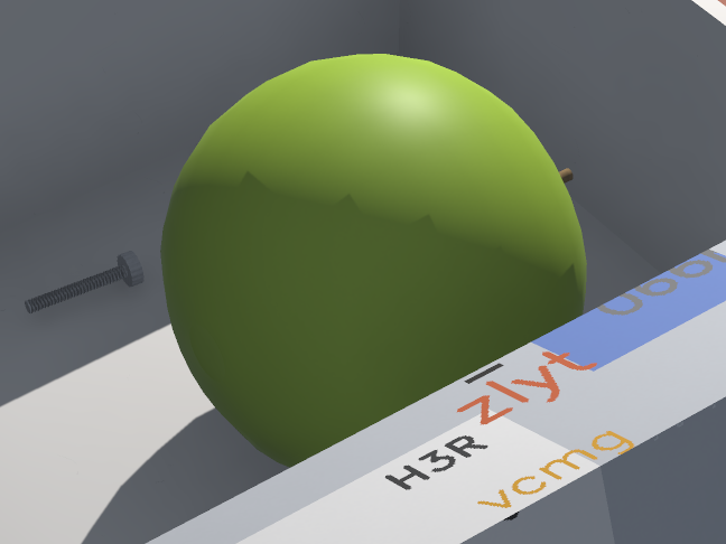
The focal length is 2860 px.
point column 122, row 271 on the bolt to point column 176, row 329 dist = 6 cm
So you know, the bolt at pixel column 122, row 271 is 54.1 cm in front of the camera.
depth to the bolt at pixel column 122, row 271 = 54.1 cm
